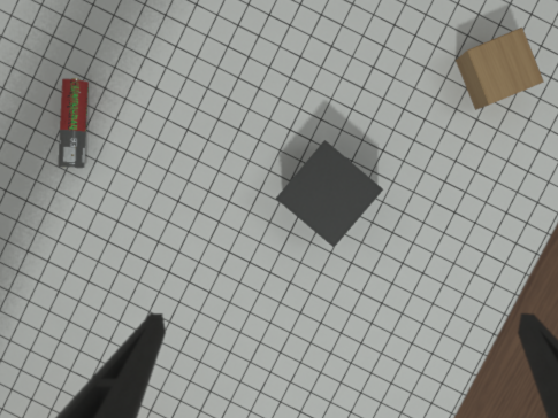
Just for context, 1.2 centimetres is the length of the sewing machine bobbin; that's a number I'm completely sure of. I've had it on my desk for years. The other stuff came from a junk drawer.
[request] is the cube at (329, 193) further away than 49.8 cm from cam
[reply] No.
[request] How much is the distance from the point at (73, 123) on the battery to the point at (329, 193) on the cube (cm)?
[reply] Approx. 19.8 cm.
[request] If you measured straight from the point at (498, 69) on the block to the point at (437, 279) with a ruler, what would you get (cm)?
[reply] Approx. 16.2 cm.
